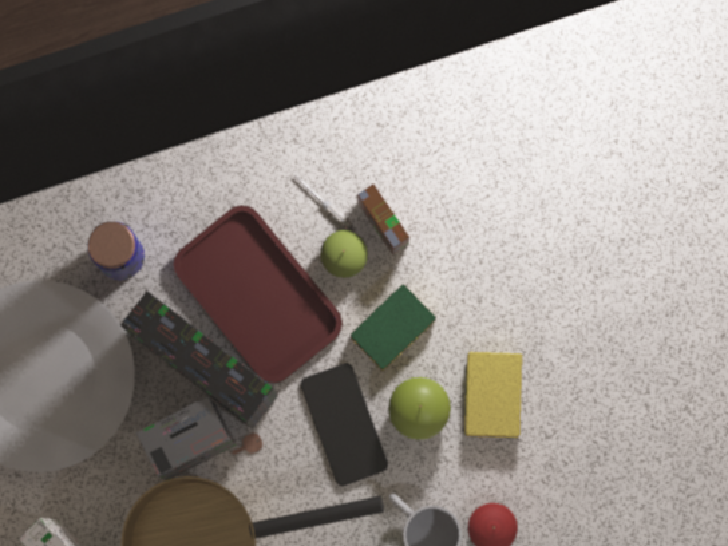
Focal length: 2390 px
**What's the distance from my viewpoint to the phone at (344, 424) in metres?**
3.12m, roughly.

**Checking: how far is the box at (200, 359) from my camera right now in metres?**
The camera is 2.96m from the box at (200, 359).

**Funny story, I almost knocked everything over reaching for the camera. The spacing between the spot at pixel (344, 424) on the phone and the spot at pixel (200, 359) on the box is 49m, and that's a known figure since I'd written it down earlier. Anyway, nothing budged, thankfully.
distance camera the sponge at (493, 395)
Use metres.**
Maybe 3.11m.

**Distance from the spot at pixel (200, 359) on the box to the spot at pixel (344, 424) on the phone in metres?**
I think there's been a mix-up: it looks like 0.26m, not 49m.

